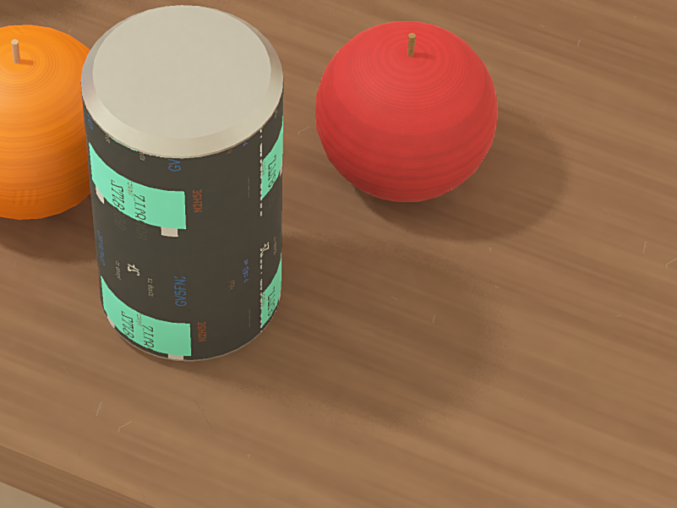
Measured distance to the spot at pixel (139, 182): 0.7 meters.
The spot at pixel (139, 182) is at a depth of 0.7 meters.
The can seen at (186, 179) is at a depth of 0.69 meters.
